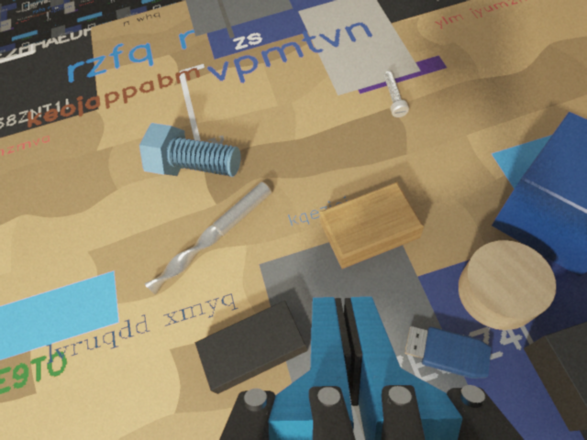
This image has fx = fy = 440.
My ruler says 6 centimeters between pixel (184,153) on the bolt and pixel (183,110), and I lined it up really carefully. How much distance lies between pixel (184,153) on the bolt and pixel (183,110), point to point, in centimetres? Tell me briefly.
6 centimeters
